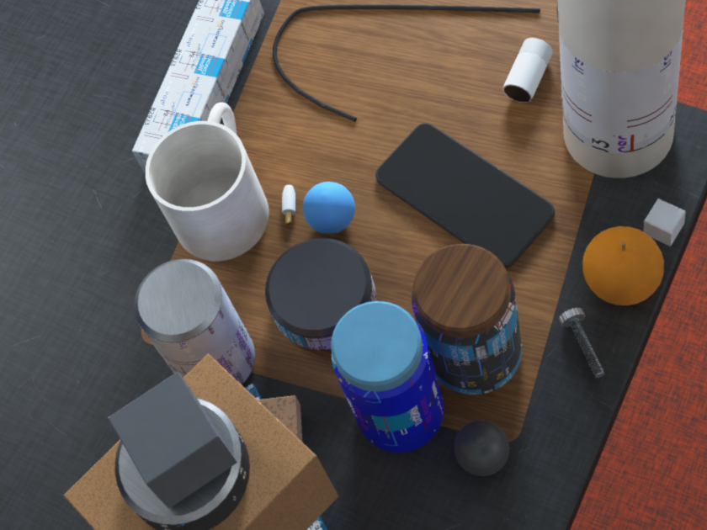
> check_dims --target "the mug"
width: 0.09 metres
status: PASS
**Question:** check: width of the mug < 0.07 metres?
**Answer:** No

